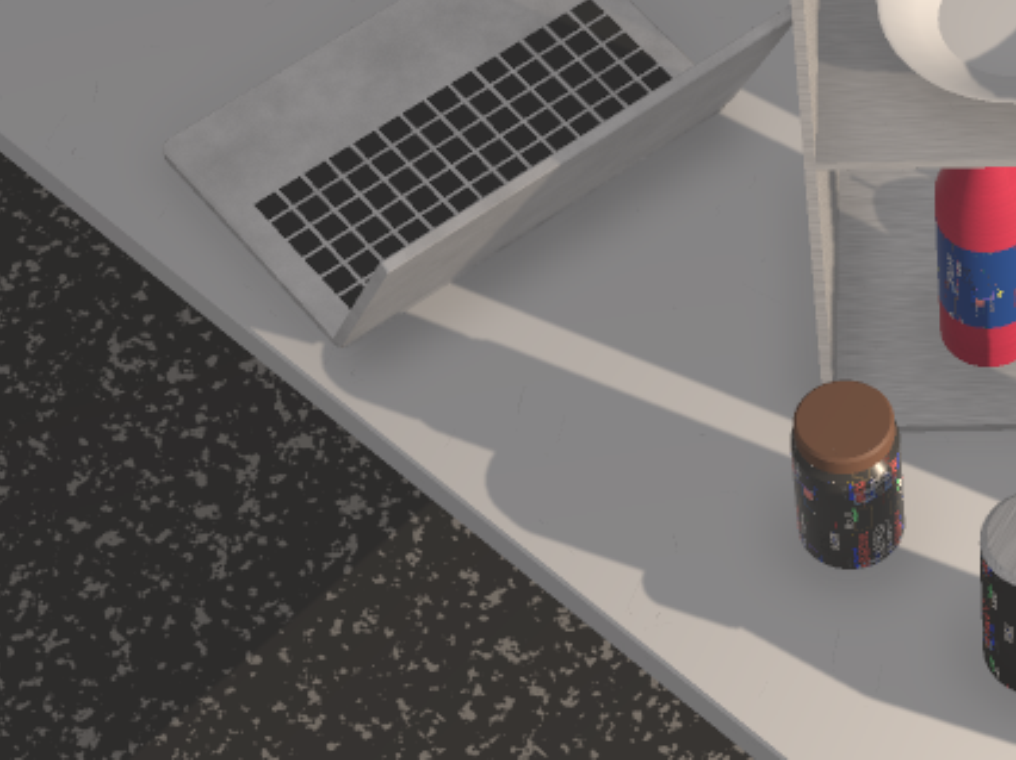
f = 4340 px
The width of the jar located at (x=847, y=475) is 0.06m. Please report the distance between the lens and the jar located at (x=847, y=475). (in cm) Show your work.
True span = 6.0 cm (given)
Endpoints: (794, 478), (899, 472)
Span in the image = sqrt((899 - 794)^2 + (478 - 472)^2) = 105 px
Depth = focal length * true span / span in the image = 4340 * 6.0 / 105 = 248.0 cm
